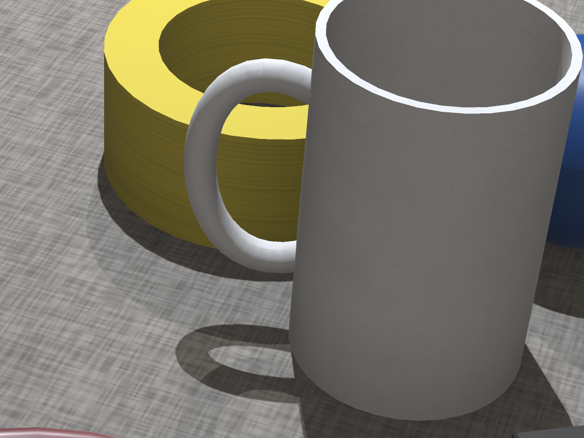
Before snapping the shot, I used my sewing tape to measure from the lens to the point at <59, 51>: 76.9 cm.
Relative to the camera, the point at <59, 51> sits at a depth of 76.9 cm.
